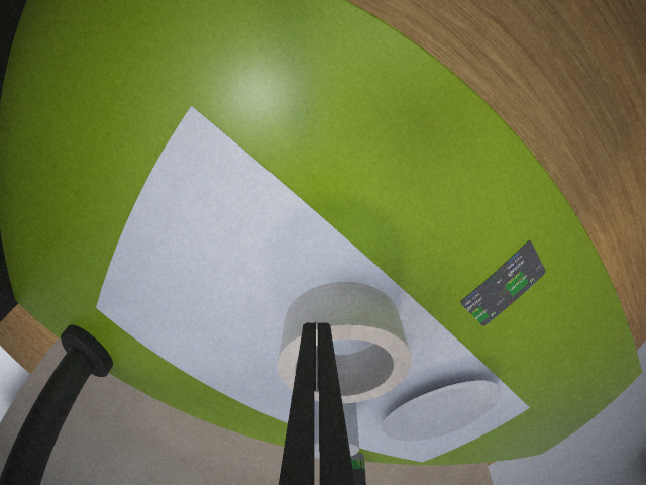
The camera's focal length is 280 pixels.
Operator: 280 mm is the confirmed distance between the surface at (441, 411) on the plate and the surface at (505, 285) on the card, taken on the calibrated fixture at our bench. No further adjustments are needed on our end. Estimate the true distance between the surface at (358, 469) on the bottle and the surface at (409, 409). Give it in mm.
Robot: 233 mm
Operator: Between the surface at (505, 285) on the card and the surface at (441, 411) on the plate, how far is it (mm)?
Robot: 280 mm
